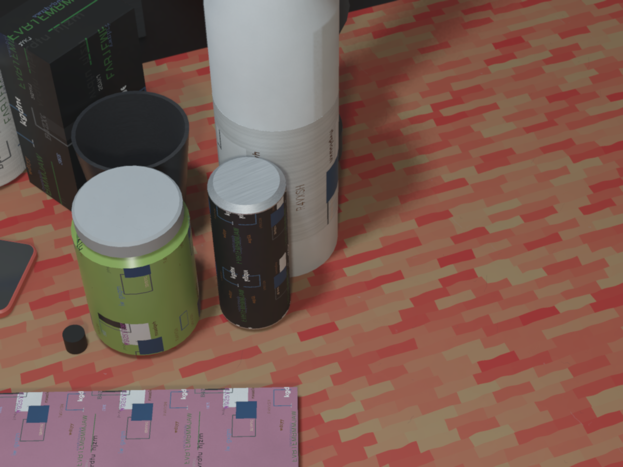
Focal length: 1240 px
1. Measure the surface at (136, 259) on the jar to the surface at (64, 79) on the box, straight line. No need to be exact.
16 centimeters.
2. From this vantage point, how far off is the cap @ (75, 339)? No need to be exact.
90 centimeters.
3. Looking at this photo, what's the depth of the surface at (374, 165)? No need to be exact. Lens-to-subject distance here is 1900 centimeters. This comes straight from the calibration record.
I think there's been a mix-up: it looks like 103 centimeters, not 1900 centimeters.
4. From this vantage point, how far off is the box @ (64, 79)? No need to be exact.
89 centimeters.
